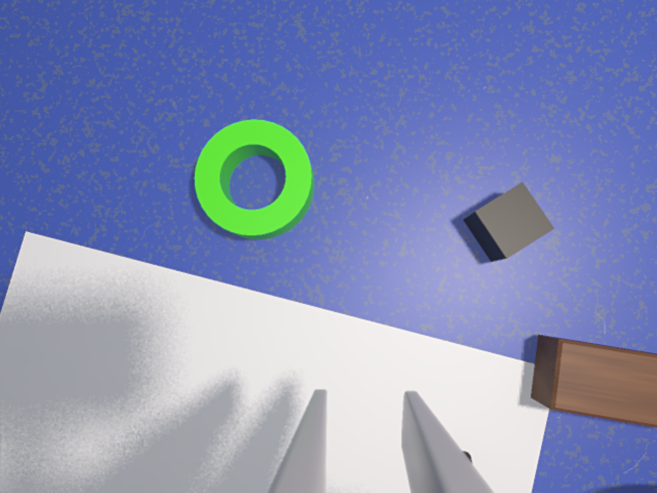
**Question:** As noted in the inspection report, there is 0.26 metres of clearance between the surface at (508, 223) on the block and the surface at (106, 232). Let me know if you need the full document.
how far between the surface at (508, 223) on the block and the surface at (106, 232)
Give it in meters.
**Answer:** 0.26 metres

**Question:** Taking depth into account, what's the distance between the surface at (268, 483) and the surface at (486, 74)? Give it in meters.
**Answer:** About 0.302 metres

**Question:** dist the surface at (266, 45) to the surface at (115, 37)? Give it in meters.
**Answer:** About 0.107 metres

